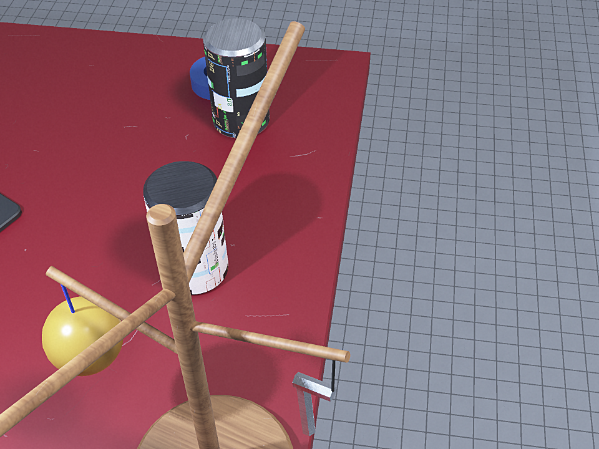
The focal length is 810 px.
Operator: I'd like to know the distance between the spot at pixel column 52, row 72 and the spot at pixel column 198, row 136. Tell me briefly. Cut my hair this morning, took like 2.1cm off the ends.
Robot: Around 22.6cm, point to point.
